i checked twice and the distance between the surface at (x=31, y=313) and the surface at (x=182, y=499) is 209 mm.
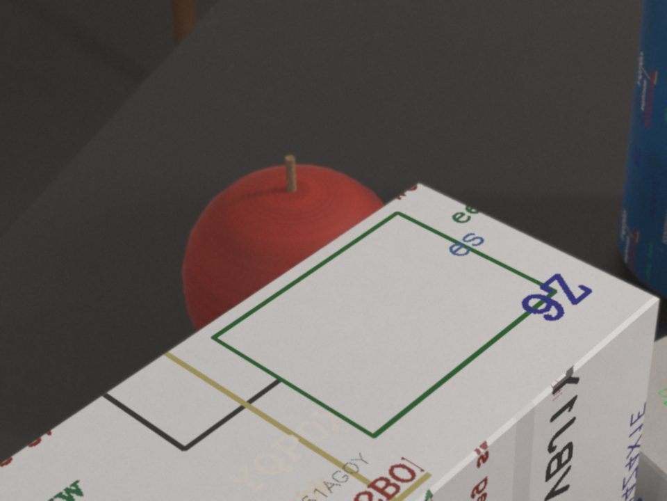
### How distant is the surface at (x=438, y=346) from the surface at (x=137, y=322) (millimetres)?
180

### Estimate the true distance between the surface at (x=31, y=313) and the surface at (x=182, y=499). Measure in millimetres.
209

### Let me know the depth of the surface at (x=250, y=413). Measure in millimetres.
275

